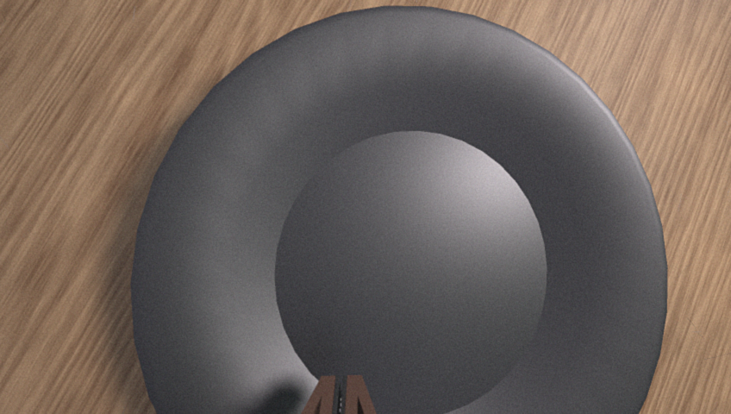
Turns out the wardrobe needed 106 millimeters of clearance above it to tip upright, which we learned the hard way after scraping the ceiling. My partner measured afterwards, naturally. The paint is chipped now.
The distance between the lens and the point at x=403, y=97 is 154 millimeters.
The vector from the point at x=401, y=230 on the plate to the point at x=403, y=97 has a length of 51 millimeters.
